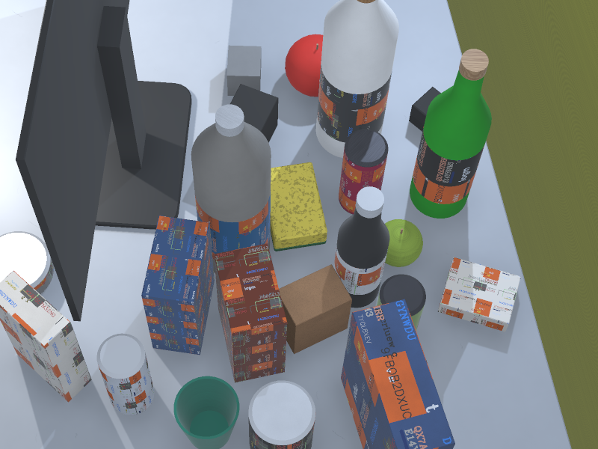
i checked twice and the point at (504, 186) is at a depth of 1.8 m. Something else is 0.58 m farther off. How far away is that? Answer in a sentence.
That comes to 2.38 m.
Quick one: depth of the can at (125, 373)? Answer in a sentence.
The camera is 1.05 m from the can at (125, 373).
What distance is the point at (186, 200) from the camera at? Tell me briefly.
1.25 m.
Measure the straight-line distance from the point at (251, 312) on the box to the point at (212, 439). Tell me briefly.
0.12 m
